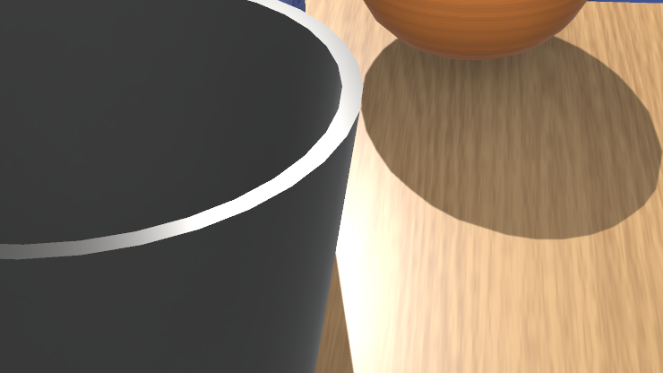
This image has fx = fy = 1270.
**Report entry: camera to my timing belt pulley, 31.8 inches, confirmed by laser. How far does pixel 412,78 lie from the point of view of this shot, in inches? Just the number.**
13.7

